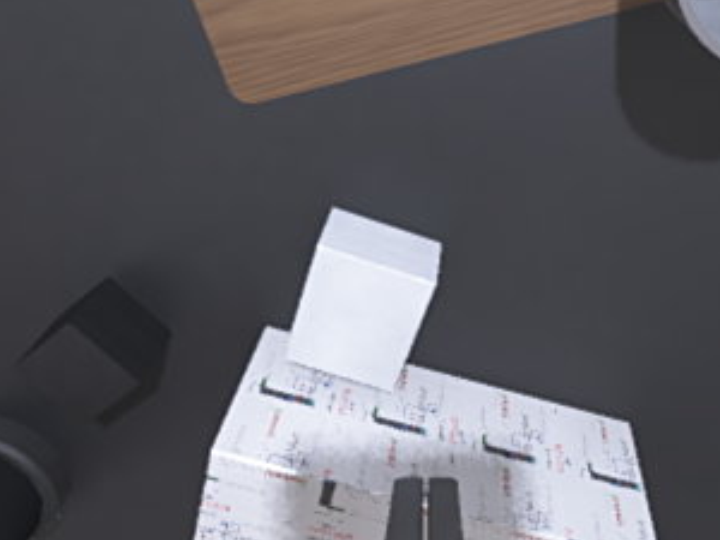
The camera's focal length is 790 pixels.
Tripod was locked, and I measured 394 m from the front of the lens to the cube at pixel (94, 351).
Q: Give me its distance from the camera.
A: It looks closer to 394 millimetres, so I'd double-check that 394 m.
